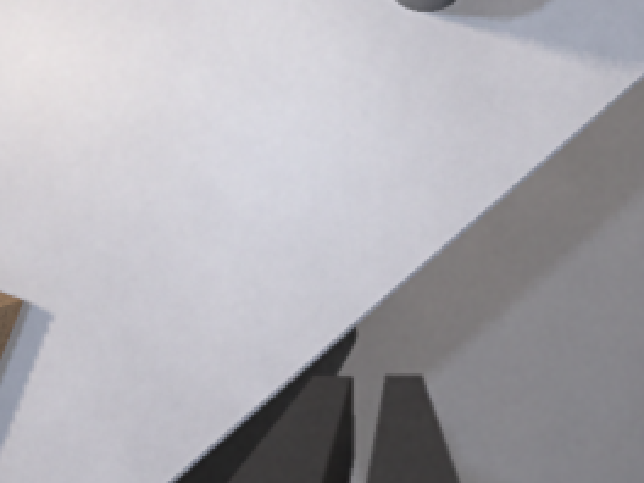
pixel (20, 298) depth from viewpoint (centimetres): 37
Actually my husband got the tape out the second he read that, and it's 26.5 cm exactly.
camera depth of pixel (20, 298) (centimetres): 26.5
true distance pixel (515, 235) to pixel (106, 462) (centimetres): 56.5
